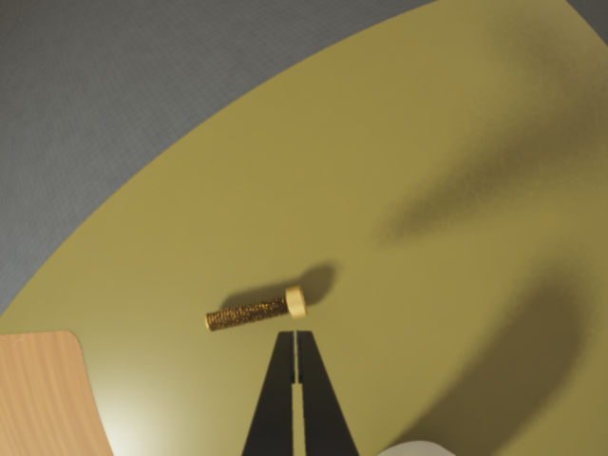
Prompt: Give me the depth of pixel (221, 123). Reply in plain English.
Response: Pixel (221, 123) is at a depth of 0.167 metres.

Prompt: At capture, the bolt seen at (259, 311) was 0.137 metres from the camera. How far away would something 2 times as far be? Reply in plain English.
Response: Going by the figure you gave, it's 0.274 metres.

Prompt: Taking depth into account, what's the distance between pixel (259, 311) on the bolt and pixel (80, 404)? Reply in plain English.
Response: A string stretched from pixel (259, 311) on the bolt to pixel (80, 404) would measure 0.145 metres.

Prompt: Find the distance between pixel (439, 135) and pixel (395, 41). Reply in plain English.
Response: The vector from pixel (439, 135) to pixel (395, 41) has a length of 0.079 metres.

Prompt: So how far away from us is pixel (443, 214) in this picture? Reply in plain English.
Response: The distance from the camera to pixel (443, 214) is 0.158 metres.

